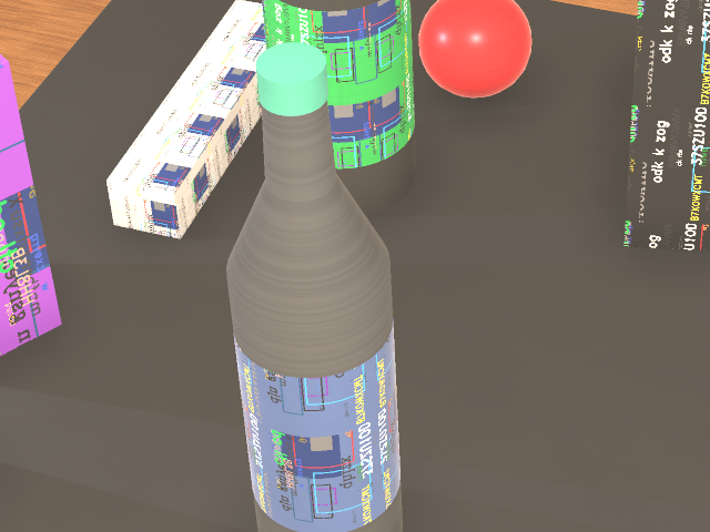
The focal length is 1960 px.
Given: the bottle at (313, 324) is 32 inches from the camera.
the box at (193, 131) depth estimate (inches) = 44.7
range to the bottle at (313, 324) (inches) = 32
